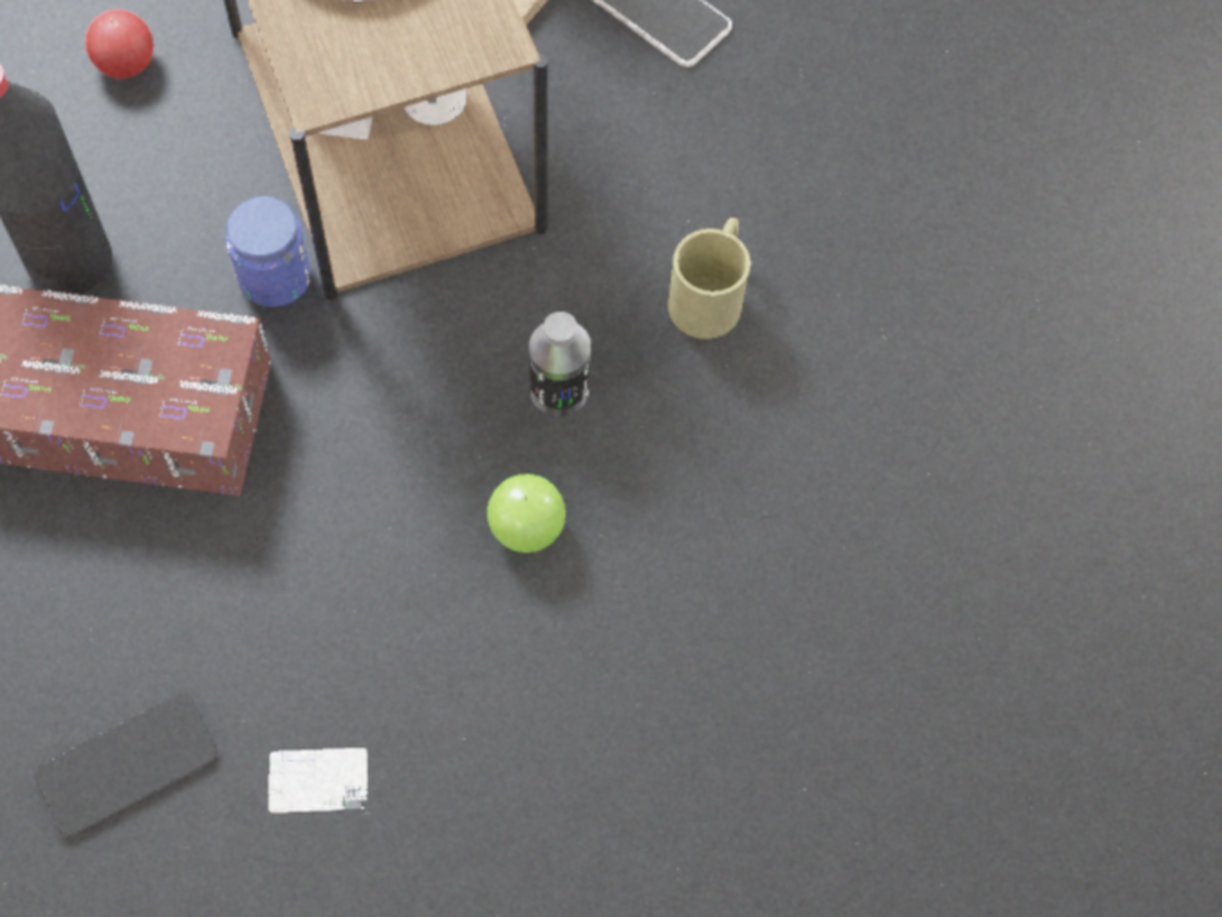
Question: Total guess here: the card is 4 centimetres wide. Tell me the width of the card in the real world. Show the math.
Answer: Depth ~ 165.4 cm
Edges: (316, 752), (318, 810)
Apparent size = sqrt((318 - 316)**2 + (810 - 752)**2) = 58 px
Focal length ~ 1840 px
True size = depth * apparent size / focal length = 165.4 * 58 / 1840 = 5.2 cm
